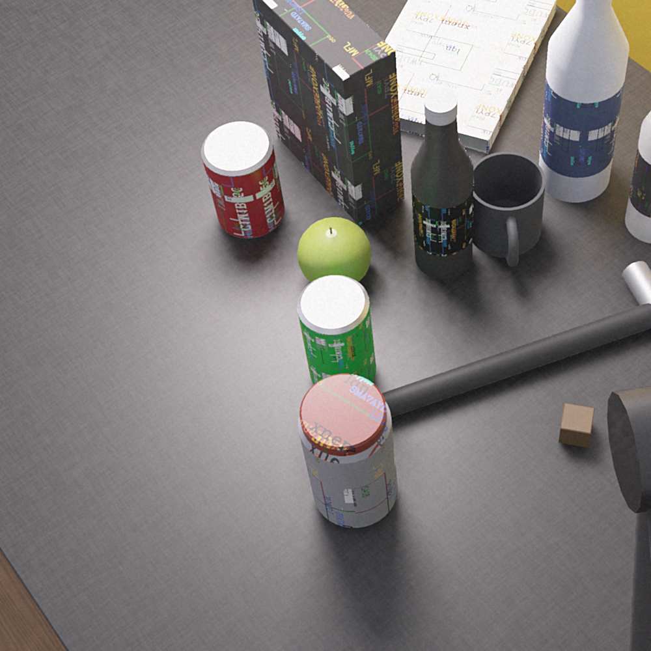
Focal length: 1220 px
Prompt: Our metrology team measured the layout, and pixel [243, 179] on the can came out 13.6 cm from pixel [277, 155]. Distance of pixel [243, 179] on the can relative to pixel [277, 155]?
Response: 13.6 cm

